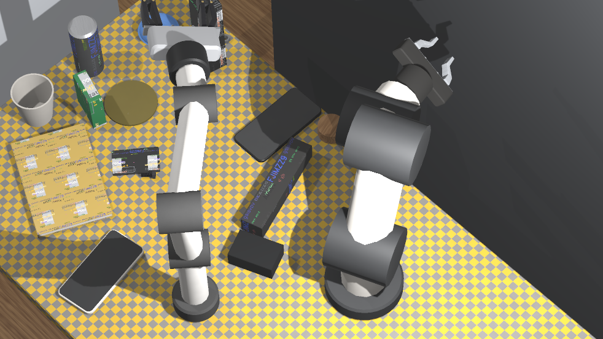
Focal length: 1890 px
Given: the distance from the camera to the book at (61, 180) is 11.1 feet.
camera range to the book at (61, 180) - 11.1 feet
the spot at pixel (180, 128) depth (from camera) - 9.6 feet
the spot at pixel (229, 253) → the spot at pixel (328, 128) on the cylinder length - 1 foot
